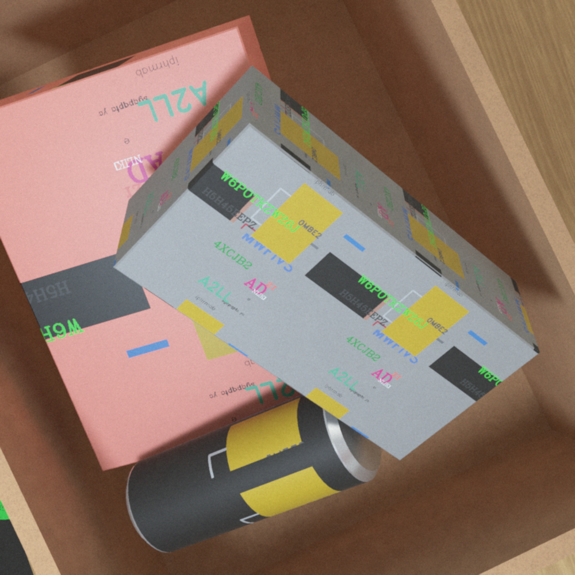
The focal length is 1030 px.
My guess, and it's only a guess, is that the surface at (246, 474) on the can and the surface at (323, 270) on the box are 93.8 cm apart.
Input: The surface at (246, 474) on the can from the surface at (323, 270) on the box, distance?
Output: The distance is about 12.9 cm.
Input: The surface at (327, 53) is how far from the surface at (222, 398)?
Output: That's roughly 27.6 cm.
